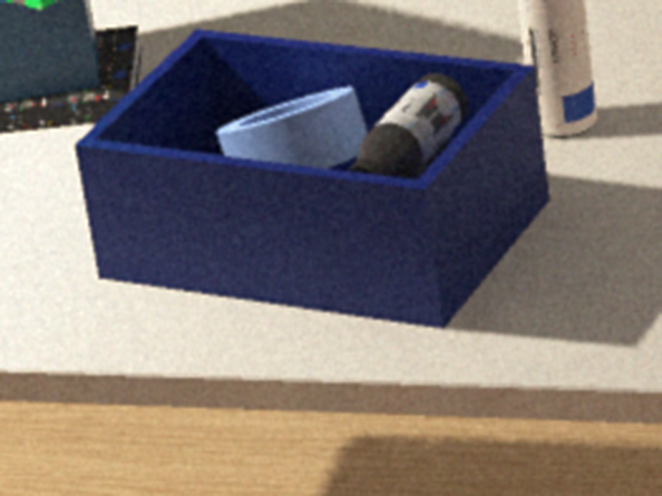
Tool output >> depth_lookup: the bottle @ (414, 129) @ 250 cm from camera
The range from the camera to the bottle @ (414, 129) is 250 cm.
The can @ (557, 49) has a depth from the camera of 264 cm.
